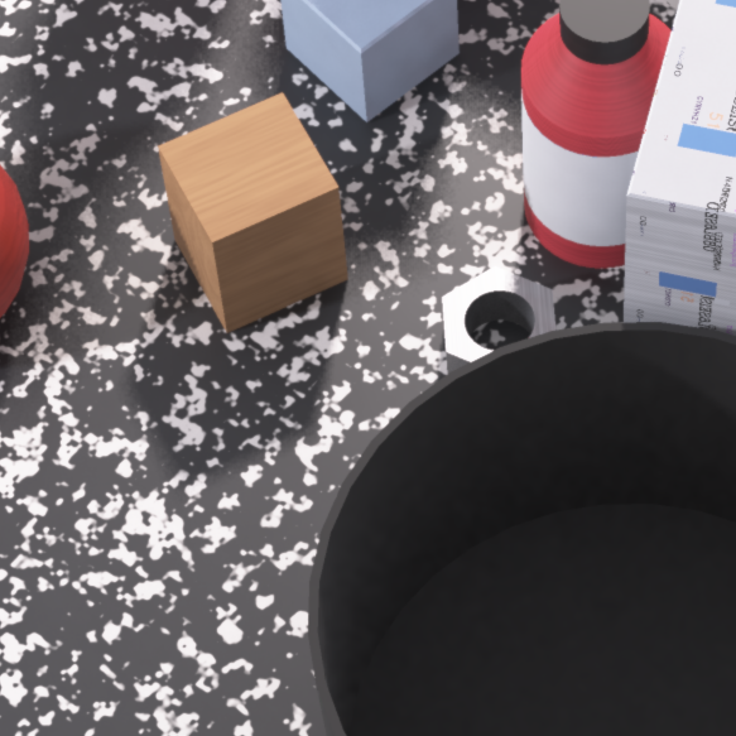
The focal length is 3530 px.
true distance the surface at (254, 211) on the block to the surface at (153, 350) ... 7.5 cm
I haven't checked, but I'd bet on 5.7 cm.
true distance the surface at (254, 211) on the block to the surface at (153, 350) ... 7.5 cm
